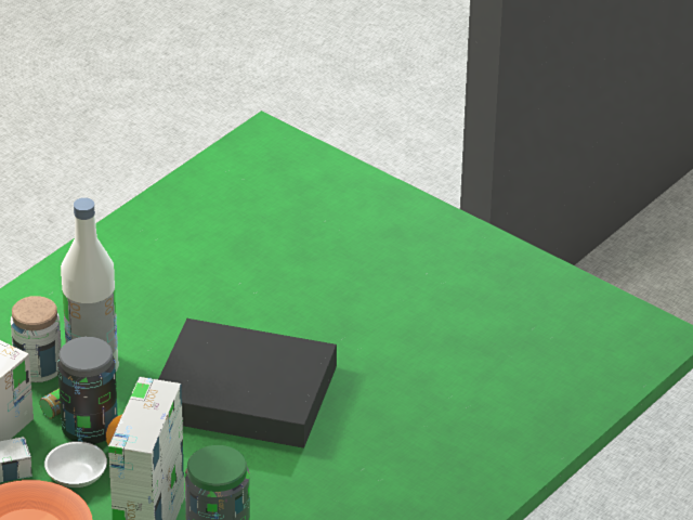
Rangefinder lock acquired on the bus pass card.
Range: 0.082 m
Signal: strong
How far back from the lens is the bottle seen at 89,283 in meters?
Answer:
4.1 m
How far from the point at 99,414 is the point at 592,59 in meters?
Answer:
1.5 m
